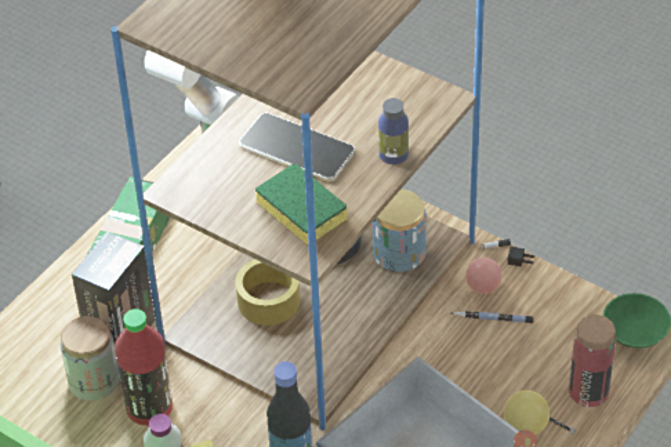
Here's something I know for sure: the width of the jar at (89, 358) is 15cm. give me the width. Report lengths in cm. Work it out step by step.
Physical span ~ 15.0 cm (given)
There's nothing to calculate: the width is 15.0 cm.
